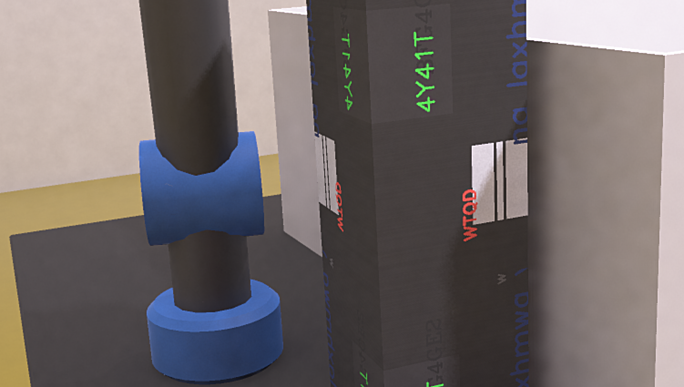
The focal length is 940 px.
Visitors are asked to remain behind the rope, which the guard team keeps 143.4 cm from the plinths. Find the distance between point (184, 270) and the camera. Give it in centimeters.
The camera is separated from point (184, 270) by 48 cm.

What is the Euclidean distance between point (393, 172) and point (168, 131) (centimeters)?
Measured in 3D, the distance from point (393, 172) to point (168, 131) is 13.3 cm.

